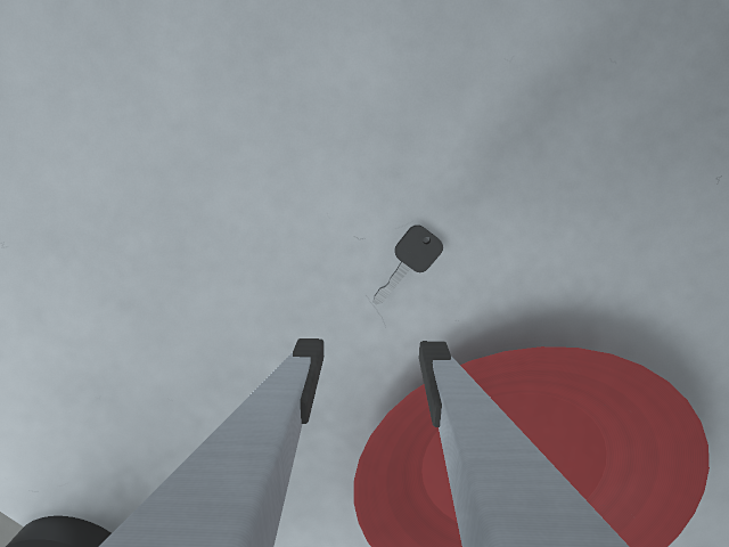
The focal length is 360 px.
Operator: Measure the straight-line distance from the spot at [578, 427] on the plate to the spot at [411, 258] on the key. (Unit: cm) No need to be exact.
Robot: 16
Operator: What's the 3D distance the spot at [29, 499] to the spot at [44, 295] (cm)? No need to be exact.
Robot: 17
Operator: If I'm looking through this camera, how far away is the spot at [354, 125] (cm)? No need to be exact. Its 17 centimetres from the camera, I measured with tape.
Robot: 17
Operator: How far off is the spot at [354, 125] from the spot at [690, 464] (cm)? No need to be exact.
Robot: 27
